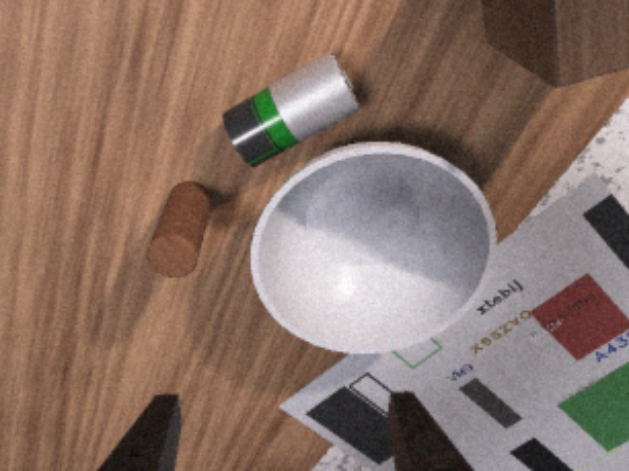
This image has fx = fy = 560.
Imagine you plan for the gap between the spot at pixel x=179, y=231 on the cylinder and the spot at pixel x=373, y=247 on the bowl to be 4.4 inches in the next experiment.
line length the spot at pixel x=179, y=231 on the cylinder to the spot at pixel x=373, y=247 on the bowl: 3.9 inches.
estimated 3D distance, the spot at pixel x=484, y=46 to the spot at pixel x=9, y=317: 10.4 inches.
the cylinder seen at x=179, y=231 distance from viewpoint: 8.4 inches.
